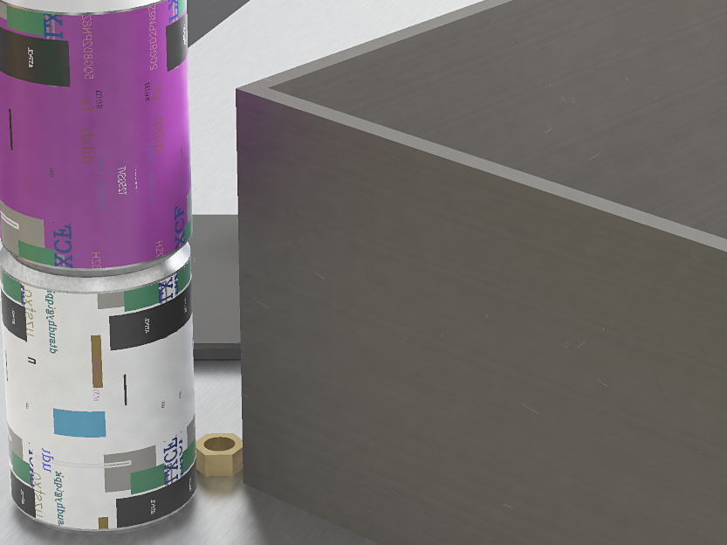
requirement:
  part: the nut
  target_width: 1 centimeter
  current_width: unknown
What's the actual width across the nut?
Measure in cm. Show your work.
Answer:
Depth ≈ 120.7 cm
Edges: (196, 455), (242, 455)
Size in the image = 242 - 196 = 46 px
Focal length ≈ 2970 px
Real size = depth · size in the image / focal length = 120.7 · 46 / 2970 = 1.9 cm
